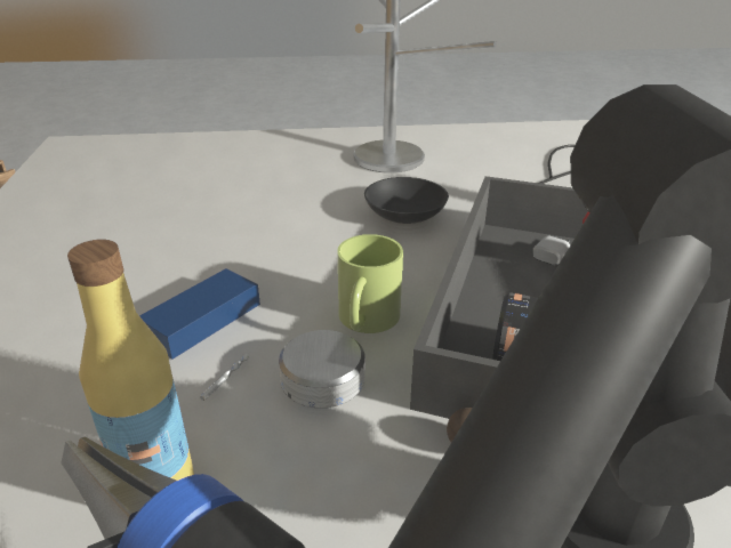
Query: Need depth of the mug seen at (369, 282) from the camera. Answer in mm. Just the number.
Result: 649
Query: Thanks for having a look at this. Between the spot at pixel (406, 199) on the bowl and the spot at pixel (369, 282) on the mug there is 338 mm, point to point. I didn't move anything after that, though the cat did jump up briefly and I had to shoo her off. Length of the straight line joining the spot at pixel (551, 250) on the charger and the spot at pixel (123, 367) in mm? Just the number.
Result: 565
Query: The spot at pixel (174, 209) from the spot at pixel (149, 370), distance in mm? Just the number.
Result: 563
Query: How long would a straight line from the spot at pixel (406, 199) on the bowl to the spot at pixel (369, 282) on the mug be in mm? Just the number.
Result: 338
